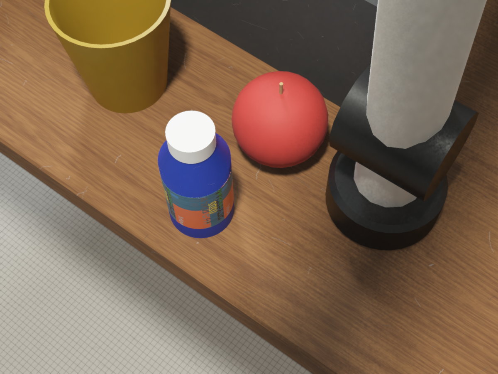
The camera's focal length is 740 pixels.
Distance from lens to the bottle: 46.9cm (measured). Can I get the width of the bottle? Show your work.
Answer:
Distance ≈ 46.9 cm, as given
Edges: (162, 181), (231, 167)
Size in the image = √((231 − 162)² + (181 − 167)²) = 70 px
True size = distance × size in the image / focal length = 46.9 × 70 / 740 = 4.4 cm
